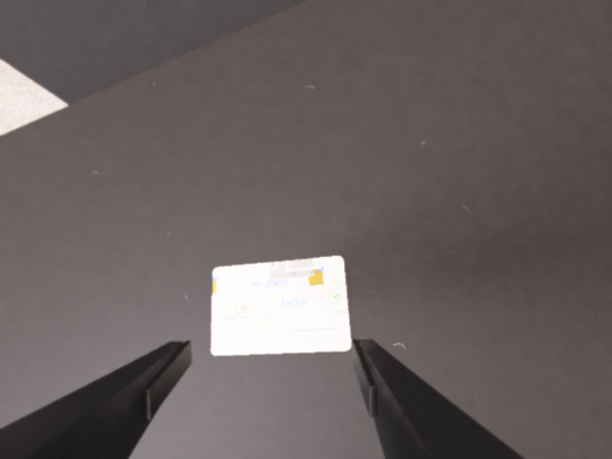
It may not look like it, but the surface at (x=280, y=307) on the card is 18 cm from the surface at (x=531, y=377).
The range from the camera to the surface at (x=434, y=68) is 27.9 cm.
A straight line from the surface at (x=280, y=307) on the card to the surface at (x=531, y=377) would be 18 cm long.
